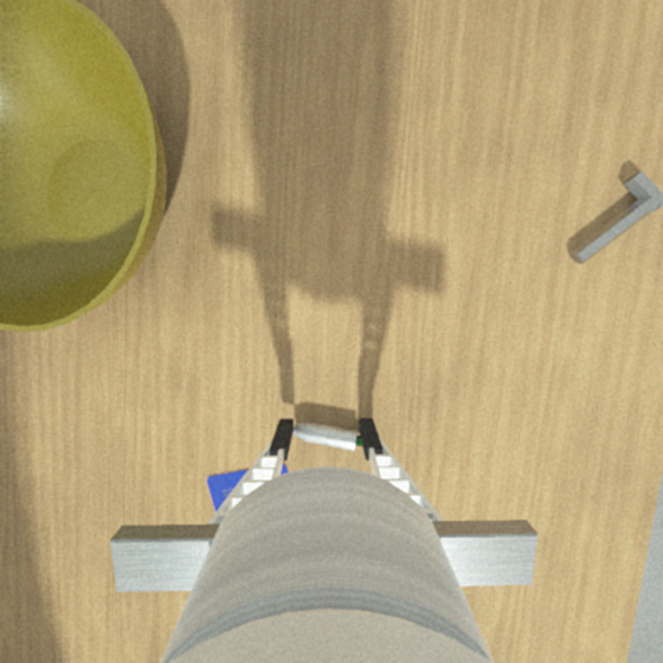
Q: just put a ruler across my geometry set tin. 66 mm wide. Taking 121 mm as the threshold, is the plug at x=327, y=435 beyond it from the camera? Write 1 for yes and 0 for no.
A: 1
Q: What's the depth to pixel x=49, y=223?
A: 194 mm
